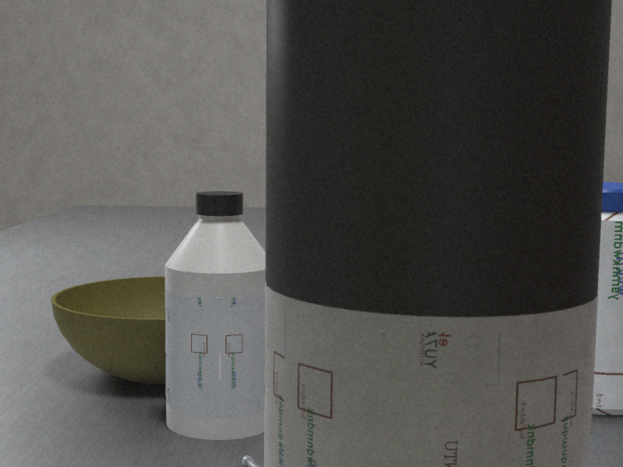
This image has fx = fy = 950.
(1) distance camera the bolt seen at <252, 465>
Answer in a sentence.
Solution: Seen from the camera, the bolt seen at <252, 465> lies at a depth of 53 cm.
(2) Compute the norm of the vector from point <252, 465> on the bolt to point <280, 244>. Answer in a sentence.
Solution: The segment joining point <252, 465> on the bolt and point <280, 244> has a length of 32 cm.
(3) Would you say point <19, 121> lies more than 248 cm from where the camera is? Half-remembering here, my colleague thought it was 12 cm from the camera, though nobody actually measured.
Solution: Yes.
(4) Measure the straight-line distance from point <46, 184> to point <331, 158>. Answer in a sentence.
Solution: Going straight from point <46, 184> to point <331, 158> covers 329 cm.
